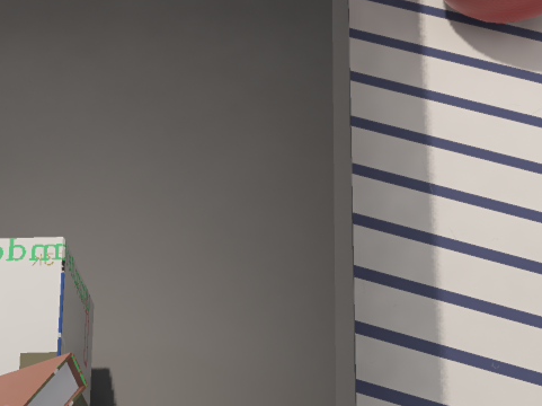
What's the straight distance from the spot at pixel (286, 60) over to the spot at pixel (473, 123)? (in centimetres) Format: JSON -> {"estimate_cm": 9}
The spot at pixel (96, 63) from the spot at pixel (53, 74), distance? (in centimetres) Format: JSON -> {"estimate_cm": 1.9}
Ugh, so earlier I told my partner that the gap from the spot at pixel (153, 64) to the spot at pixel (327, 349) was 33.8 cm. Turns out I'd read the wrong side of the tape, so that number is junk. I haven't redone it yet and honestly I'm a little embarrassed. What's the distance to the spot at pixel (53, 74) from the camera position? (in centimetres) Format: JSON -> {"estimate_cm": 80.6}
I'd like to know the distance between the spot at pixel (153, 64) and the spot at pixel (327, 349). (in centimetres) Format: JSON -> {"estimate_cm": 17.6}
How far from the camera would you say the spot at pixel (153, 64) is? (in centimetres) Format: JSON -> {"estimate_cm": 80.7}
